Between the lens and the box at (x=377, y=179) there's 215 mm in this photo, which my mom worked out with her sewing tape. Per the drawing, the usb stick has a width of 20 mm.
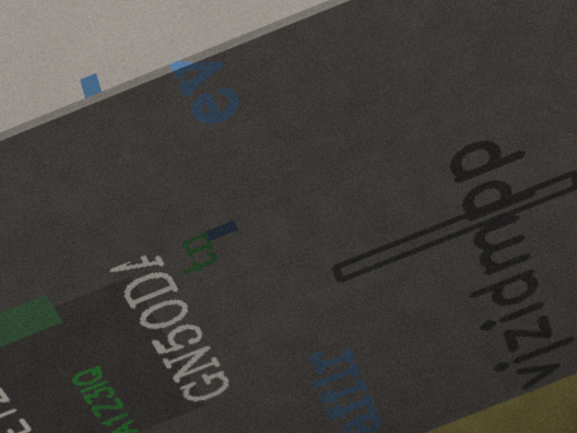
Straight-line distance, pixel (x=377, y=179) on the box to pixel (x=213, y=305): 26 mm.
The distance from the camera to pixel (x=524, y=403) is 257 mm.
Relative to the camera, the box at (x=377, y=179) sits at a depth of 215 mm.
